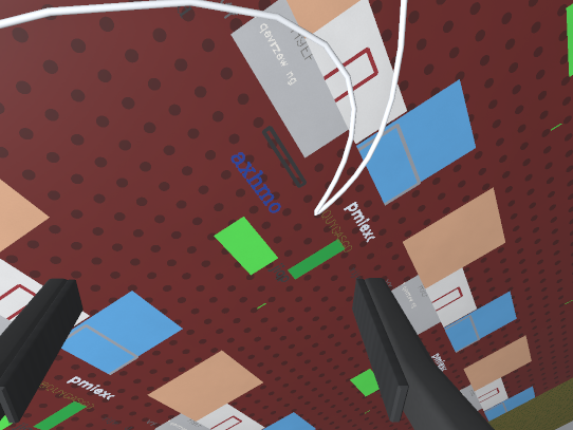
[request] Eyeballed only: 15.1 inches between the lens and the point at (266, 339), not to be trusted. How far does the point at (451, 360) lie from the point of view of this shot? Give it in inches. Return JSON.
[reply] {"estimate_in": 17.1}
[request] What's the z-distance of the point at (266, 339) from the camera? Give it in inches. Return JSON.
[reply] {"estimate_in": 12.7}
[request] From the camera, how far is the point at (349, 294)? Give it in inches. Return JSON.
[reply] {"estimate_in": 12.6}
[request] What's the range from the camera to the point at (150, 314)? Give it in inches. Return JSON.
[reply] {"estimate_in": 10.5}
